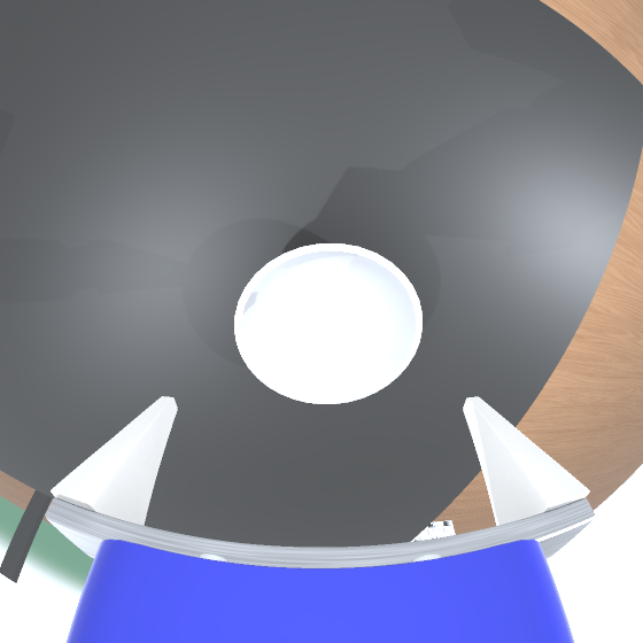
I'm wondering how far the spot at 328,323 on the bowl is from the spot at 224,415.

3.9 in

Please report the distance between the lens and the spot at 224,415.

7.7 in

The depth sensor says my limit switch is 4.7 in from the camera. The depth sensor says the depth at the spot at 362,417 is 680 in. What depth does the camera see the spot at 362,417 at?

About 7.8 in, going by the photo. Is 680 in a typo?

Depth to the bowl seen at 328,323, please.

6.2 in

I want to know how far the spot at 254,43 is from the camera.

3.7 in

